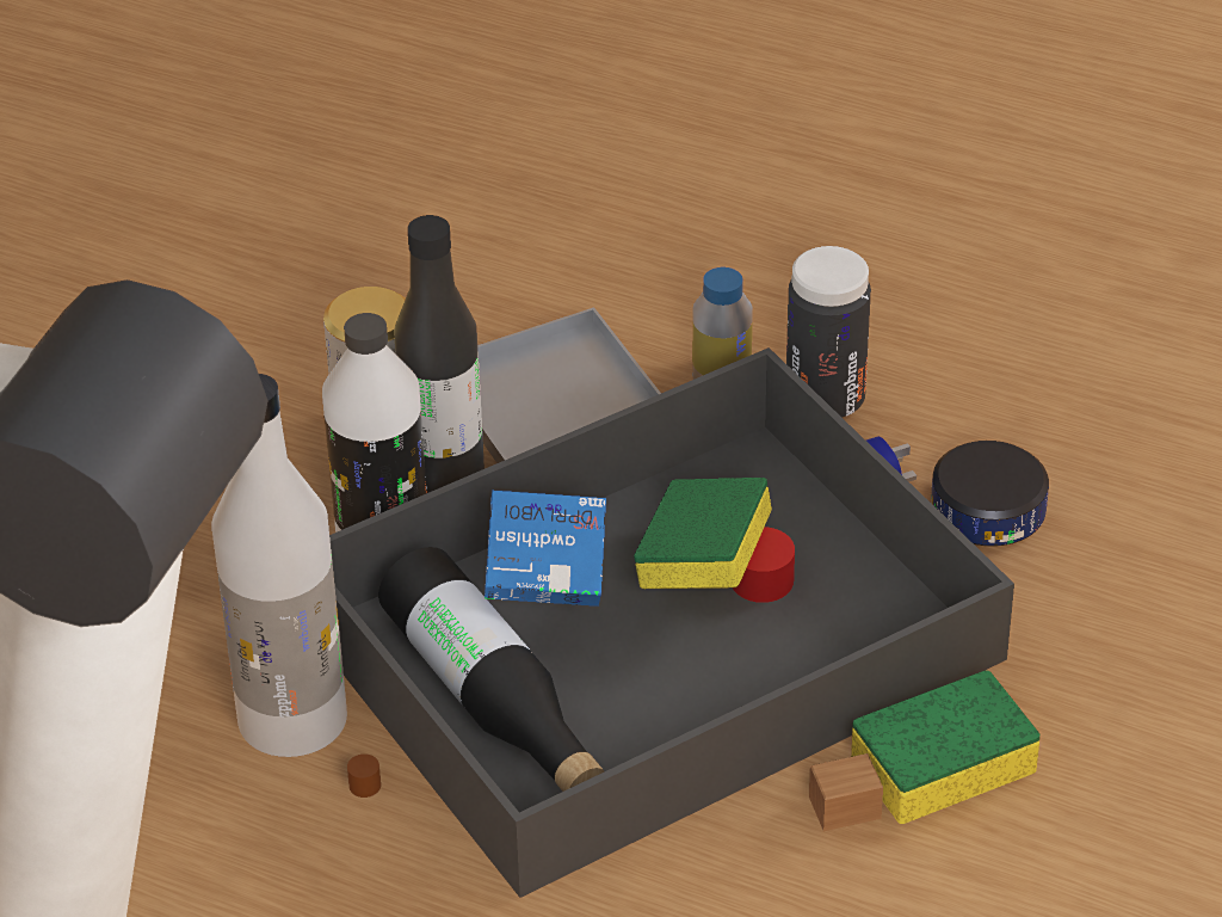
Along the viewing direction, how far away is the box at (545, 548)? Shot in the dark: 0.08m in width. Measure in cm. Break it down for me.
Real size ≈ 7.9 cm
Endpoints: (489, 544), (603, 552)
Size in the image = √((603 − 489)² + (552 − 544)²) = 114 px
Focal length ≈ 3220 px
Distance from the camera = focal length × real size / size in the image = 3220 × 7.9 / 114 = 223.1 cm
